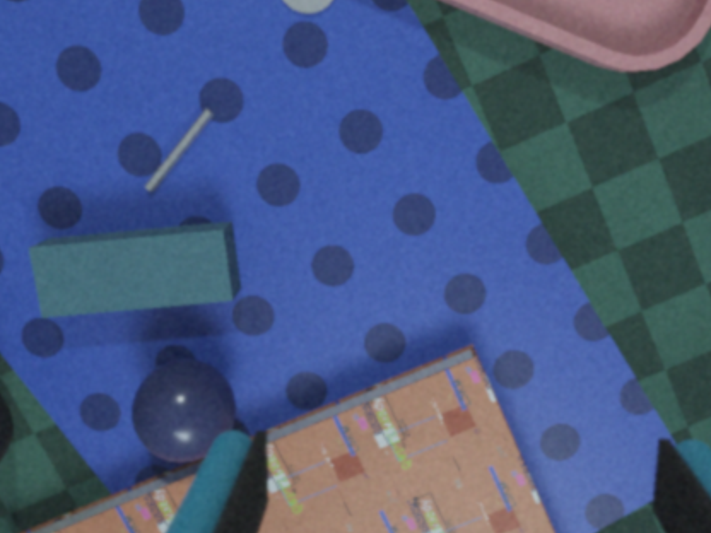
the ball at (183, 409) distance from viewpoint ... 12.1 inches
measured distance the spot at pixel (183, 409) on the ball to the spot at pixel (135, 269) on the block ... 2.3 inches
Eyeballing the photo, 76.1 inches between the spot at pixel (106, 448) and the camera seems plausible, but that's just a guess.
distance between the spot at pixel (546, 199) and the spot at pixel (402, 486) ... 5.3 inches
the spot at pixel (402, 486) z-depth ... 13.2 inches
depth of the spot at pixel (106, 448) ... 14 inches
